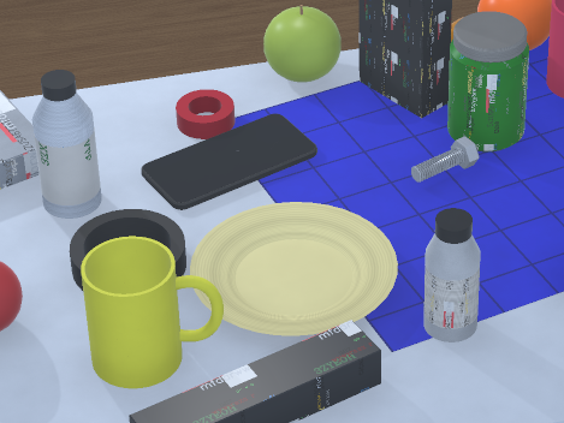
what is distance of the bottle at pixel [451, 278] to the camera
Looks like 1.56 metres.
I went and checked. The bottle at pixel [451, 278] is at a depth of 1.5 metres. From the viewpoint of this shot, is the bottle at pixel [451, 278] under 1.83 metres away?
Yep.
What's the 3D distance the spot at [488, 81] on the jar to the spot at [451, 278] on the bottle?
Straight line: 0.25 metres.
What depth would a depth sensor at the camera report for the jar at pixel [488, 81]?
That's 1.68 metres.
